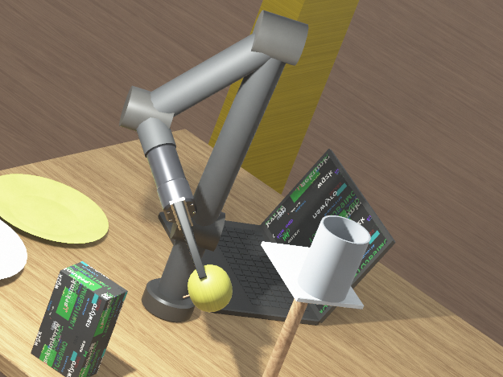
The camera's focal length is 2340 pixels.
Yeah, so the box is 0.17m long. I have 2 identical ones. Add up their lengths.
0.34m
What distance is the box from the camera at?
About 3.58m
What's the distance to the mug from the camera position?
About 3.41m
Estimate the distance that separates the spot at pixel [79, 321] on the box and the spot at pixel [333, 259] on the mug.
About 0.43m
